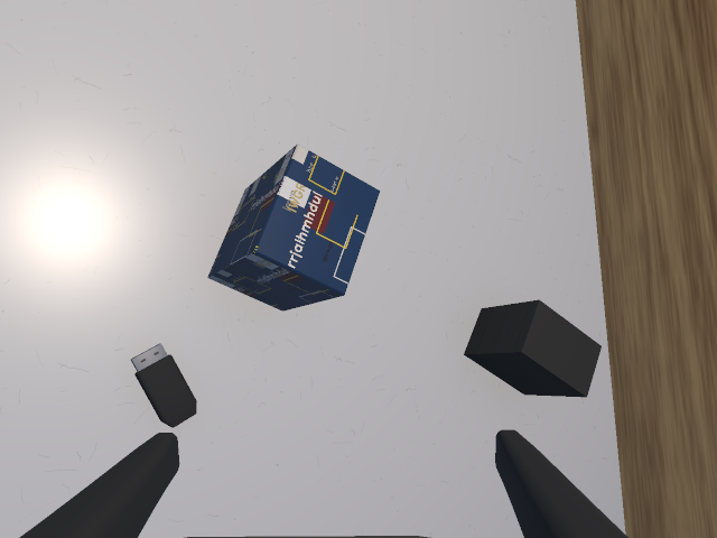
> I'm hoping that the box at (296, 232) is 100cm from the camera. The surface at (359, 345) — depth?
40.9cm
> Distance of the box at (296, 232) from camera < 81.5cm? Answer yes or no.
Yes
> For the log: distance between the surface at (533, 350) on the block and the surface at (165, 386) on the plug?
23.4cm
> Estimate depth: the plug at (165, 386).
33.6cm
